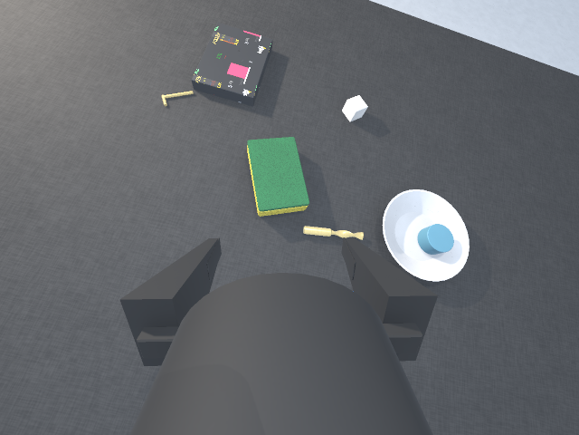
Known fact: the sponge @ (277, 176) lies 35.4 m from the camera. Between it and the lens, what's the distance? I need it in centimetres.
Roughly 35.4 centimetres. The 35.4 m figure must have the wrong number or unit.

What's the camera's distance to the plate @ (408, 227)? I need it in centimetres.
39 centimetres

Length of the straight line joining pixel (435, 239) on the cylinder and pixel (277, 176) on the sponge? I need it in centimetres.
25 centimetres

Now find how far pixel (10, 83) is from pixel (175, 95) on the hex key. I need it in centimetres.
22.9 centimetres

